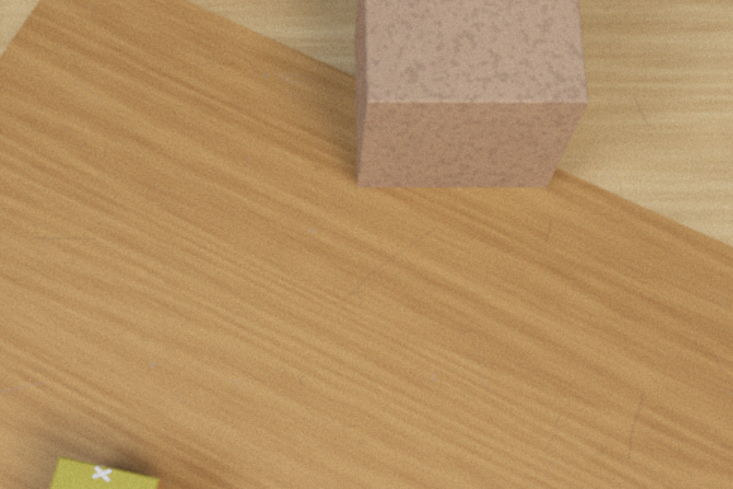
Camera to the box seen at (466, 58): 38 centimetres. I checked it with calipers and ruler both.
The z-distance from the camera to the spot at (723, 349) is 41.8 centimetres.
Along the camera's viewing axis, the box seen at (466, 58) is 38 centimetres out.
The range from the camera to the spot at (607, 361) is 41.4 centimetres.
